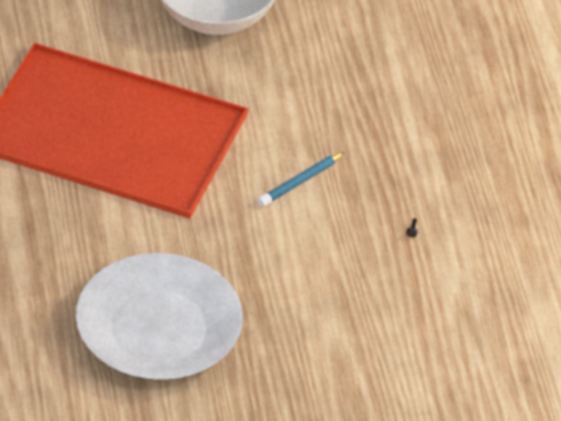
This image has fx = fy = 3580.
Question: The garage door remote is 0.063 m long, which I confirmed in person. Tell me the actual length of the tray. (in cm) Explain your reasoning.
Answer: Depth ≈ 460.9 cm
Edges: (2, 94), (219, 163)
Size in the image = √((219 − 2)² + (163 − 94)²) = 228 px
Real size = depth × size in the image / focal length = 460.9 × 228 / 3580 = 29.4 cm
